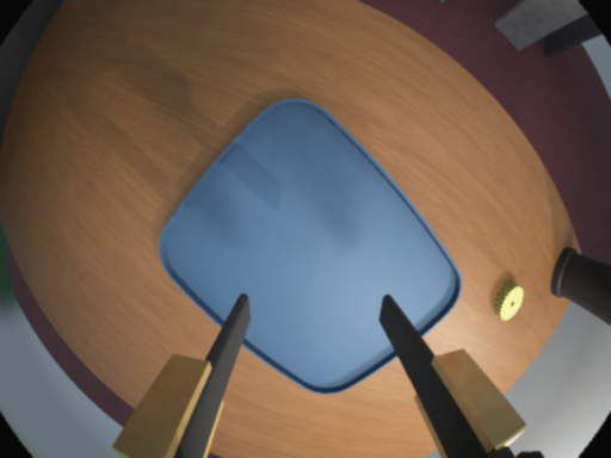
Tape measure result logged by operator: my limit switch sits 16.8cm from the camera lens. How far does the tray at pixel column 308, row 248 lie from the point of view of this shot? Approximately 19.2cm.
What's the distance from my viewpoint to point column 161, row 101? Approximately 17.3cm.
